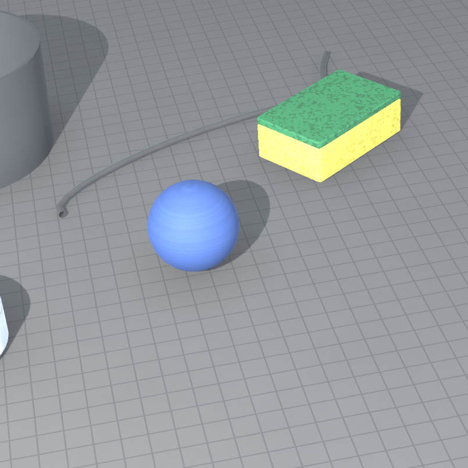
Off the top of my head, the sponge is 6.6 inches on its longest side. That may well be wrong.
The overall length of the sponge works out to 4.7 inches.
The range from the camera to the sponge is 39.1 inches.
